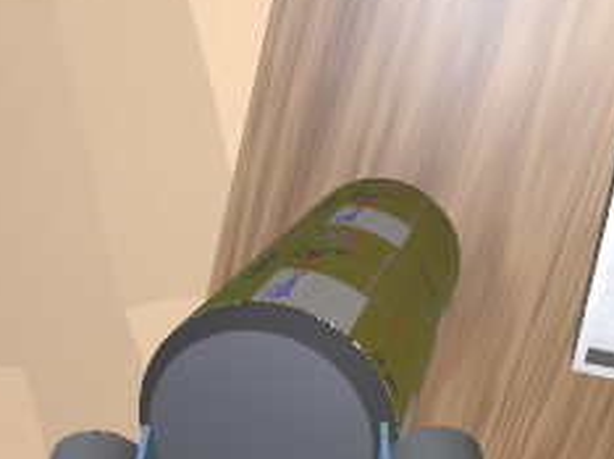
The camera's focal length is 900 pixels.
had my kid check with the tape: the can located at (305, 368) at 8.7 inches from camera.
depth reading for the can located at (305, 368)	8.7 inches.
